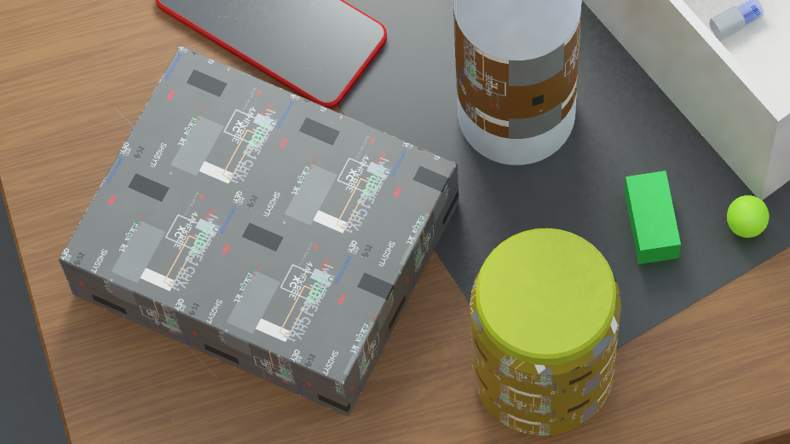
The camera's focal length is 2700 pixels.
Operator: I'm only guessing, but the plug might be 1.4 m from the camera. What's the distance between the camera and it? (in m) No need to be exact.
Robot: 1.7
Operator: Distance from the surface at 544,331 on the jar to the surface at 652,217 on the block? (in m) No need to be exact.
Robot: 0.2
